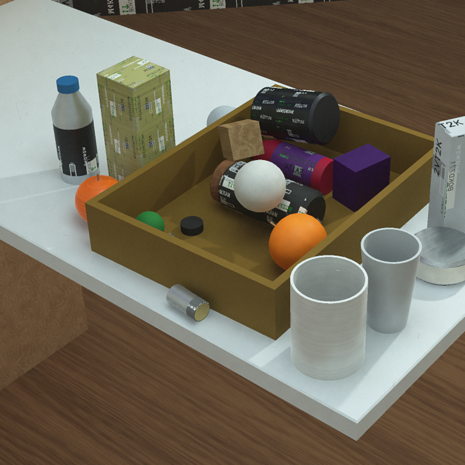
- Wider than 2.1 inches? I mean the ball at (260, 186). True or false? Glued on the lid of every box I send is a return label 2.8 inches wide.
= true
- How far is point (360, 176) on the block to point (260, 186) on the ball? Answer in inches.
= 6.6
